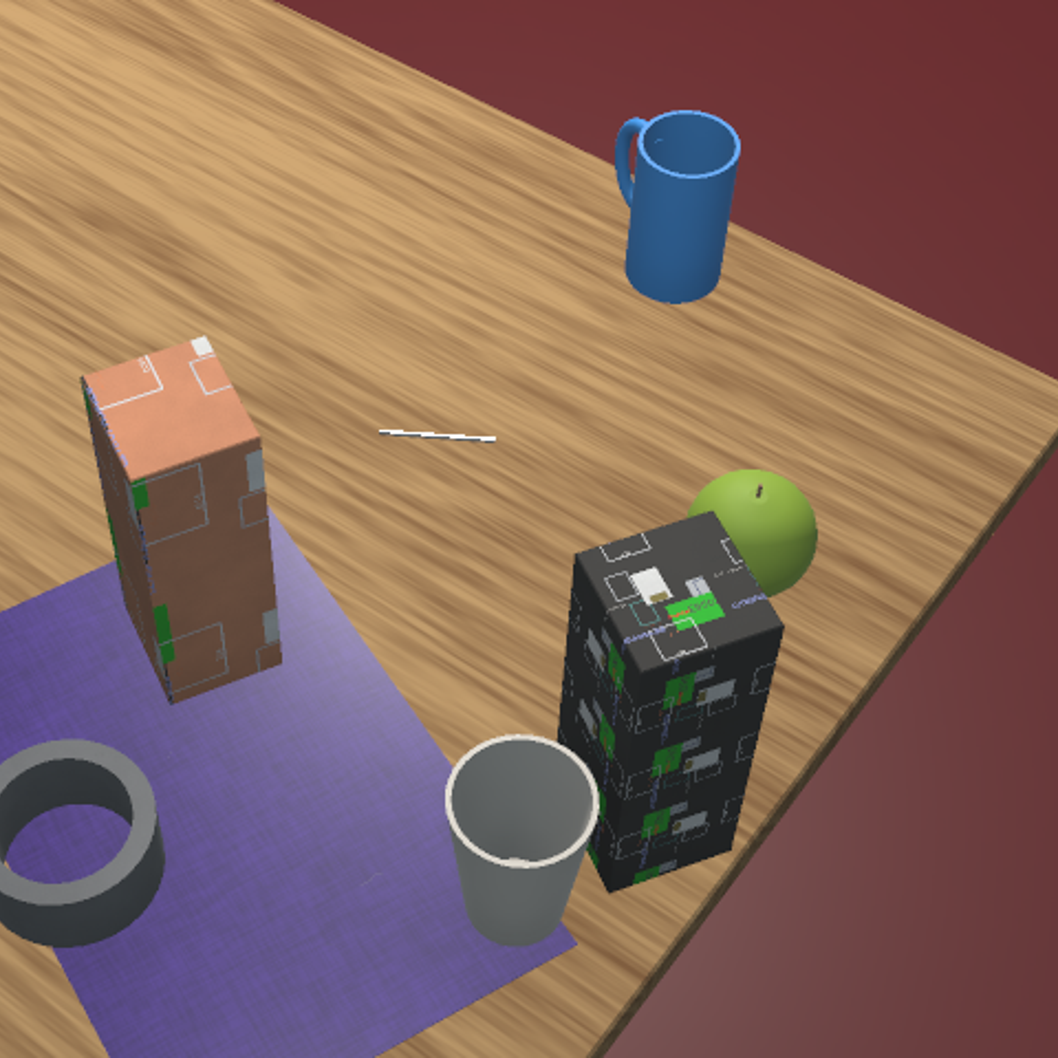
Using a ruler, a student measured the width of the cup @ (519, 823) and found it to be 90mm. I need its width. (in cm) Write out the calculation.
Physical size ≈ 9.0 cm (from the question)
No estimate is needed, so the answer is 9.0 cm.
